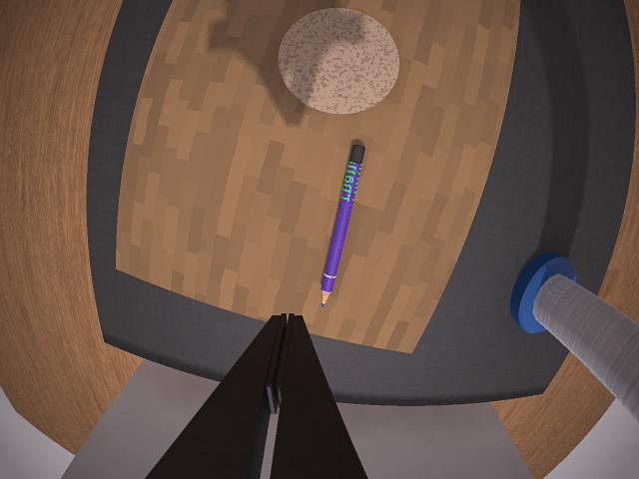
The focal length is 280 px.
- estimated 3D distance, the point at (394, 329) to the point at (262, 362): 211mm
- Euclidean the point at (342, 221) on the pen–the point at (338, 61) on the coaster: 122mm
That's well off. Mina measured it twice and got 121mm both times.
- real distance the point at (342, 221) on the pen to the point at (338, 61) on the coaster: 121mm
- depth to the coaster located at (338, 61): 177mm
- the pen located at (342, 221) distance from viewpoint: 205mm
